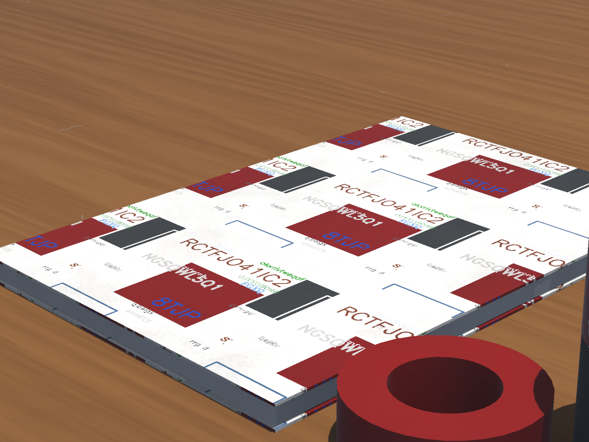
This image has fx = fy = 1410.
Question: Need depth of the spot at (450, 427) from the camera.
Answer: ~36.6 centimetres

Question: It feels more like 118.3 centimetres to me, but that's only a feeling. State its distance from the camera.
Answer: ~36.6 centimetres

